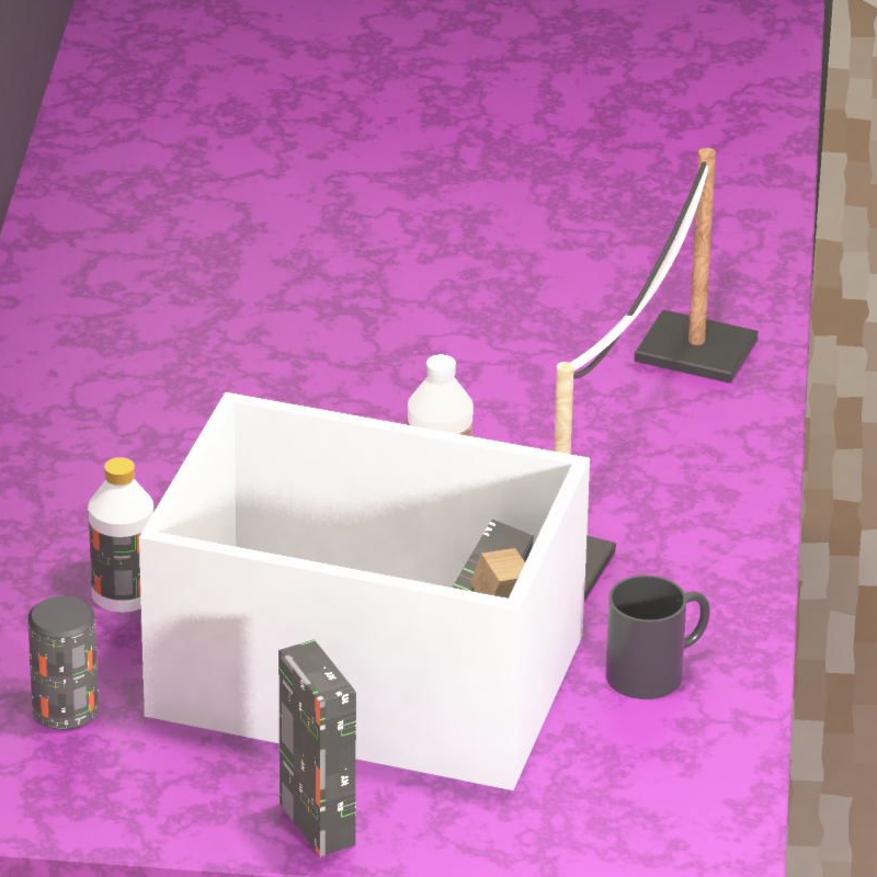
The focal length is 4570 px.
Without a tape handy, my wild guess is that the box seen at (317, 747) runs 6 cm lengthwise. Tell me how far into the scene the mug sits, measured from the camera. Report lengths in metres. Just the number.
4.51
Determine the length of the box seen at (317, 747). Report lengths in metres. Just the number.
0.21
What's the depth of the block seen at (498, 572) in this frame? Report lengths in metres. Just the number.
4.44
